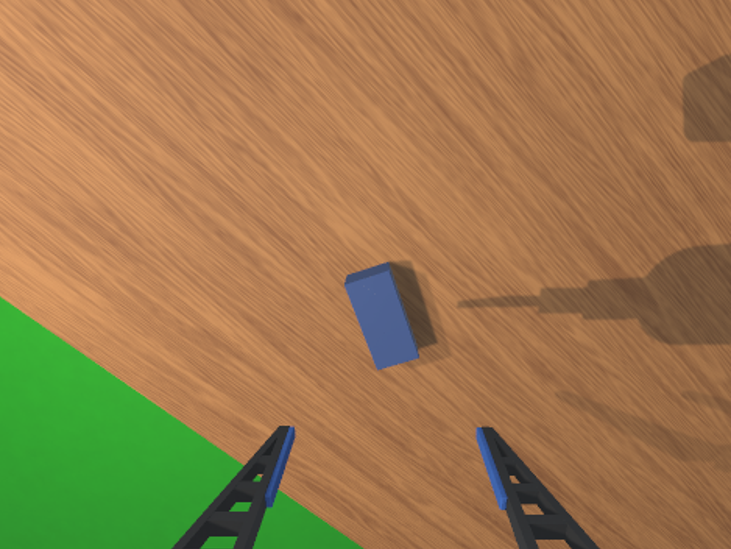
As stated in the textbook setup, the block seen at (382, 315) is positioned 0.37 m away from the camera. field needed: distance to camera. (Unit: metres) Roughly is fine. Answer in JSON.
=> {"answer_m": 0.37}
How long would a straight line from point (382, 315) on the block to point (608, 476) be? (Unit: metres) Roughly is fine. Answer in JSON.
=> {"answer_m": 0.39}
